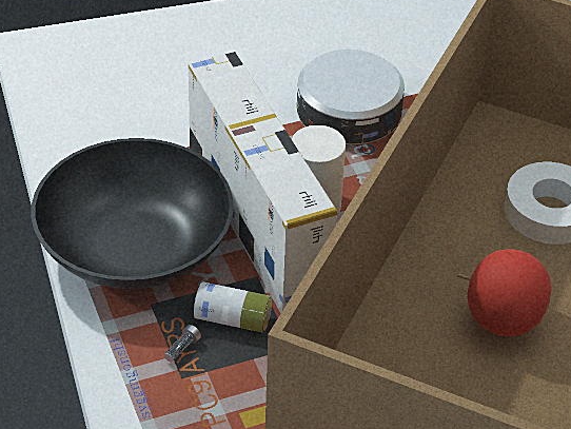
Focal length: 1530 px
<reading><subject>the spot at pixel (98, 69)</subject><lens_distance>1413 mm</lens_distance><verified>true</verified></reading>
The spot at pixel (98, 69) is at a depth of 1413 mm.
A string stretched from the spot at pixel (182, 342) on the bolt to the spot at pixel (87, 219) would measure 159 mm.
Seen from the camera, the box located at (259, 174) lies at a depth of 1169 mm.
